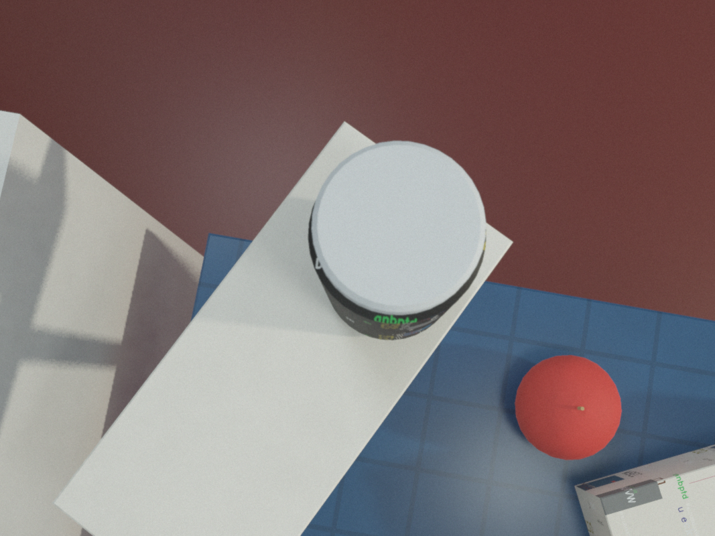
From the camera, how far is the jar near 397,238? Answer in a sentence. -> The range from the camera to the jar near 397,238 is 11.5 inches.
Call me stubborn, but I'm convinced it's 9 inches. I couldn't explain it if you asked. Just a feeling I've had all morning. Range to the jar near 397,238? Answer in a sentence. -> The camera is separated from the jar near 397,238 by 11.5 inches.
